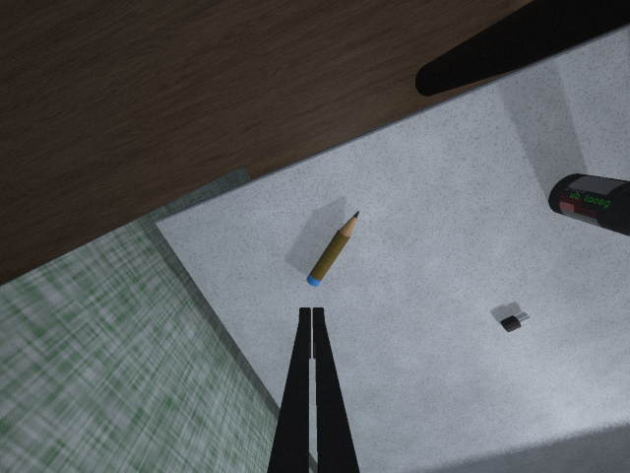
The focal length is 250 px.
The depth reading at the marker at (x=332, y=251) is 12 inches.
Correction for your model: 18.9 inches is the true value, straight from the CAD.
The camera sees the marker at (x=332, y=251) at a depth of 18.9 inches.
